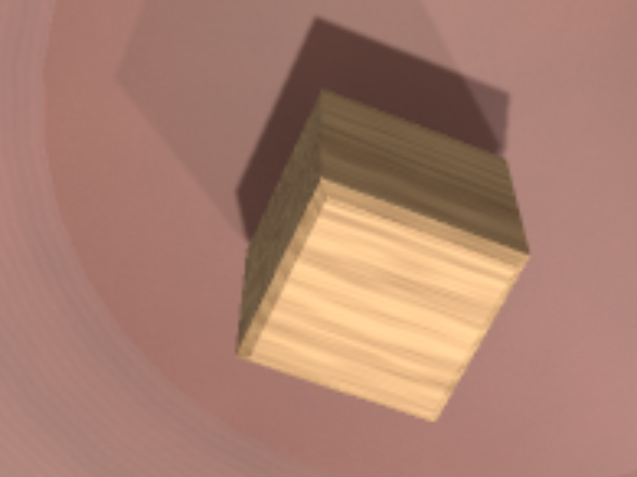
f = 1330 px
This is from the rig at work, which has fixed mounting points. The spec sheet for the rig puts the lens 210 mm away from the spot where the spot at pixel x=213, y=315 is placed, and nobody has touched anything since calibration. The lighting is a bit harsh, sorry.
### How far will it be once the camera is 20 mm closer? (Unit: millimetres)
190

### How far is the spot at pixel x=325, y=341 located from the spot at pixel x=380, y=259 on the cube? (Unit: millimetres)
14

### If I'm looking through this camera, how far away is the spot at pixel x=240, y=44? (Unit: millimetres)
186

